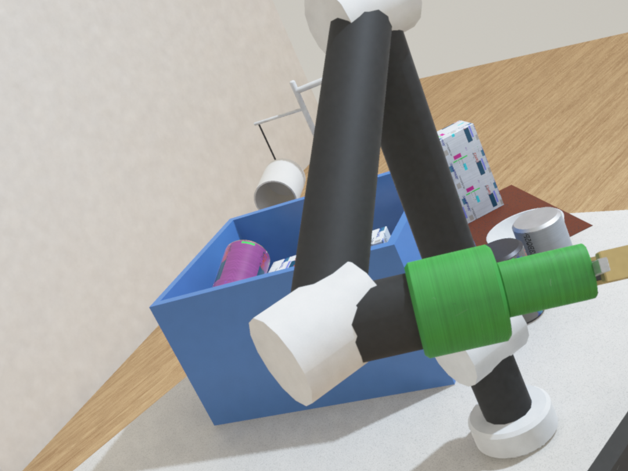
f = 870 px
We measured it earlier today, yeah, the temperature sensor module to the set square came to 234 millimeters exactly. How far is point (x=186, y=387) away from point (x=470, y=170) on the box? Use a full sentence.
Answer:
The straight-line distance between point (x=470, y=170) on the box and point (x=186, y=387) is 653 millimeters.
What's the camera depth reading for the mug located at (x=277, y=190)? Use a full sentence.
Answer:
The camera sees the mug located at (x=277, y=190) at a depth of 1724 millimeters.
